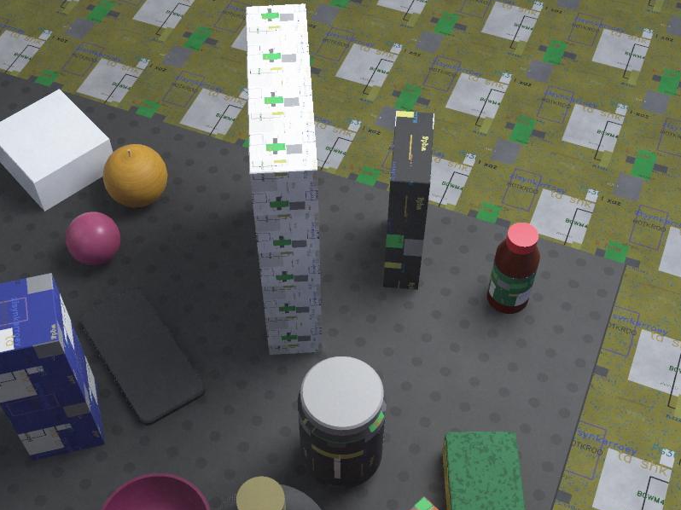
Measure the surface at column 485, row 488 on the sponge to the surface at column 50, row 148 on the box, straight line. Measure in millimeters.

611

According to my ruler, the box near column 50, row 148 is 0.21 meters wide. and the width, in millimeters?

210

